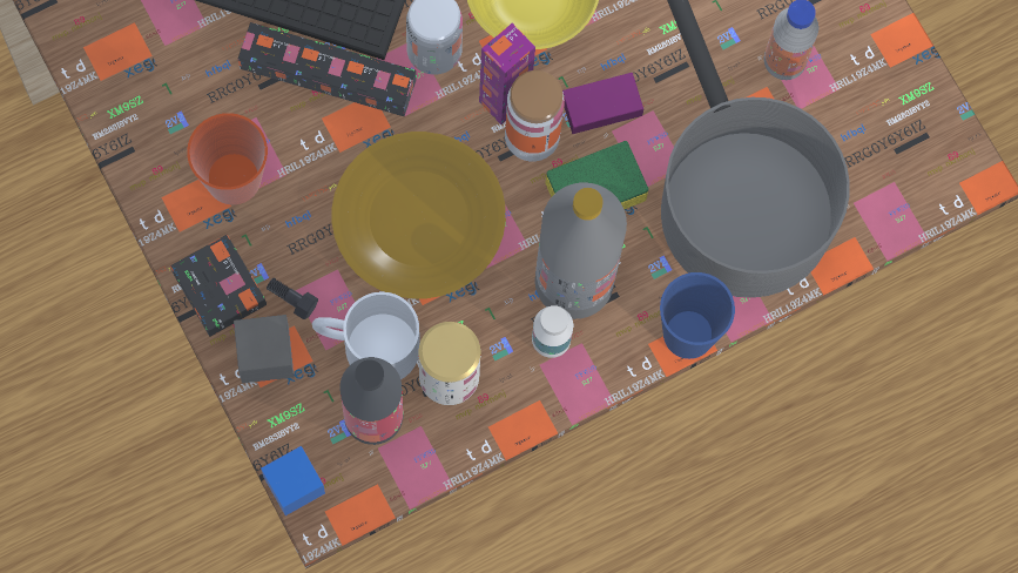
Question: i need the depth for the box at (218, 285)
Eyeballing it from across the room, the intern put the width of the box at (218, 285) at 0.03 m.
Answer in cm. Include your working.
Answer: Actual size ≈ 7.3 cm
Edge pixels: (189, 302), (247, 268)
Size in pixels = √((247 - 189)² + (302 - 268)²) = 67 px
Focal length ≈ 2930 px
Depth = focal length × actual size / size in pixels = 2930 × 7.3 / 67 = 319.2 cm
